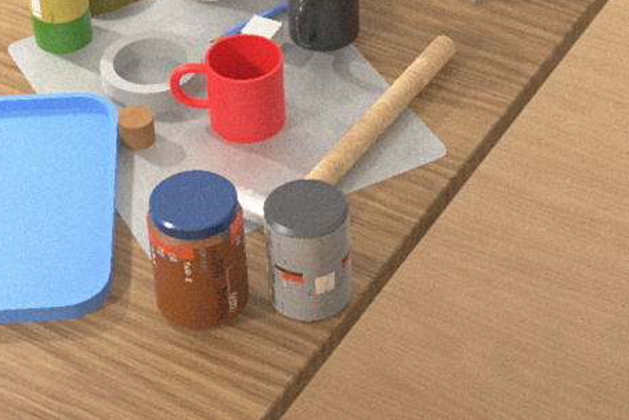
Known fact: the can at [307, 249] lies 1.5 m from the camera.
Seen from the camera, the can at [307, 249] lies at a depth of 1.5 m.
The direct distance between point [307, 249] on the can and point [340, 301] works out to 0.08 m.
